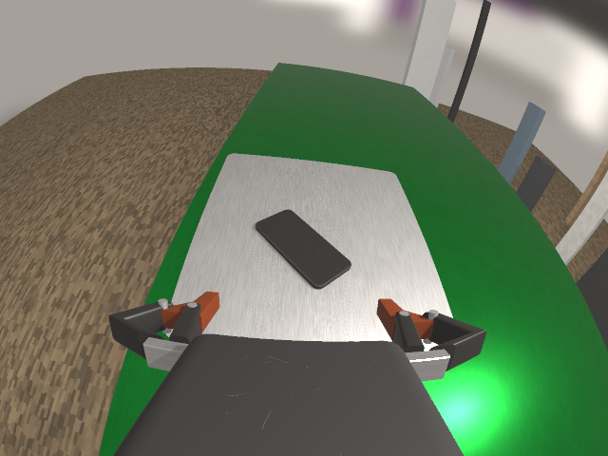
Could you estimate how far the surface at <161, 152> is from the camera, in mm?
1856
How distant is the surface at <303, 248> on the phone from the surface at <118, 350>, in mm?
934
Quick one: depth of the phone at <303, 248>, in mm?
387
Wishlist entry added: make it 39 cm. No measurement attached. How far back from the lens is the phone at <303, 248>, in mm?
387
